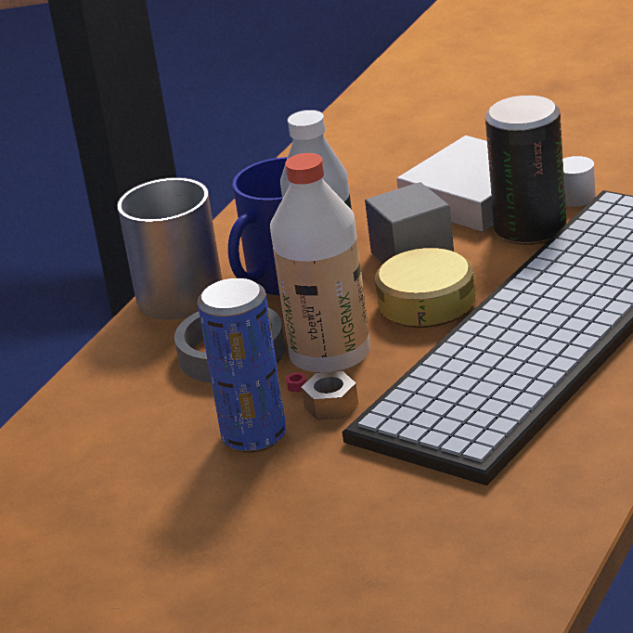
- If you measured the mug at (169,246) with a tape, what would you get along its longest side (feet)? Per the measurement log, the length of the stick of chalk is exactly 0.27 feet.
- 0.4 feet
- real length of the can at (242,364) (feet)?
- 0.5 feet
